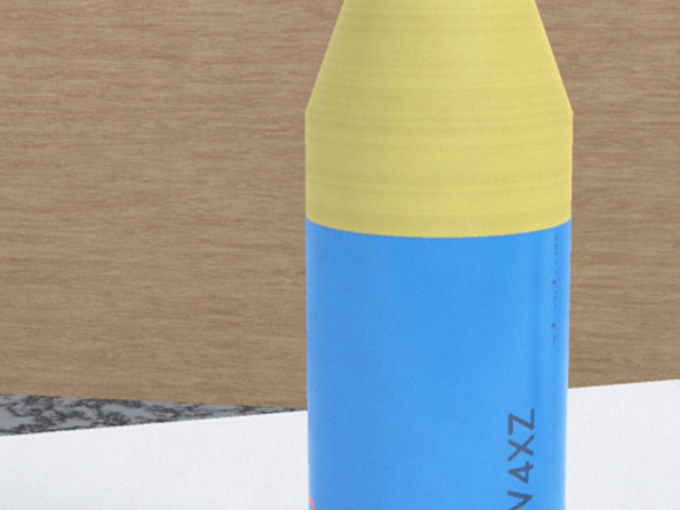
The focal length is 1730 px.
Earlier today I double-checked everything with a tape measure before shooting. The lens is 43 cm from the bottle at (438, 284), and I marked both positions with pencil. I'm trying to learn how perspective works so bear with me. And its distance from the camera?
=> The bottle at (438, 284) has a depth from the camera of 43 cm.
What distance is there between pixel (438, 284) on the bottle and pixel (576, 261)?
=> From pixel (438, 284) on the bottle to pixel (576, 261) it is 353.6 cm.
